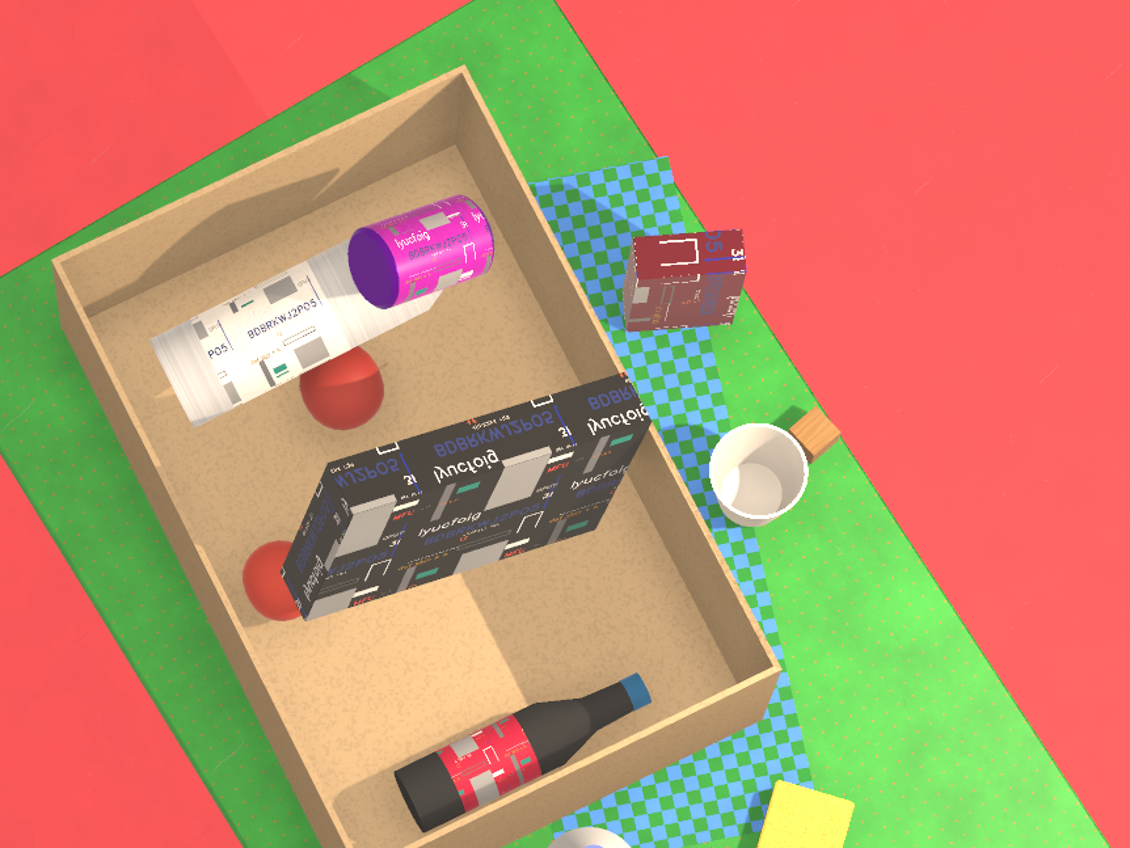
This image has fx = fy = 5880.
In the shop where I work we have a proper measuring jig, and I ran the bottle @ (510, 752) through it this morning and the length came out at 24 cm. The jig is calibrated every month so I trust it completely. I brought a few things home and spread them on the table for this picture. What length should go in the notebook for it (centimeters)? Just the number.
24

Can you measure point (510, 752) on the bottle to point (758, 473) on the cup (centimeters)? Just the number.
36

